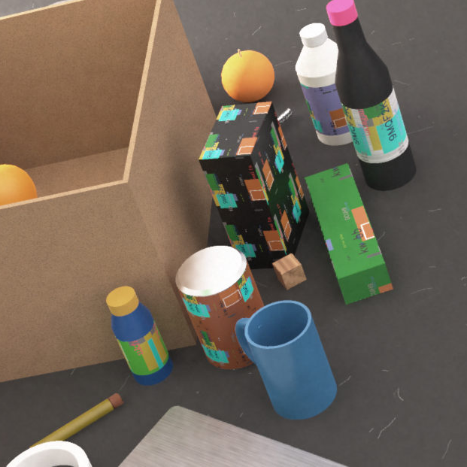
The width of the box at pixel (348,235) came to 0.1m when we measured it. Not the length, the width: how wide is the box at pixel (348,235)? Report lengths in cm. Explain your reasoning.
Actual span = 10.0 cm (given)
There's nothing to calculate: the width is 10.0 cm.
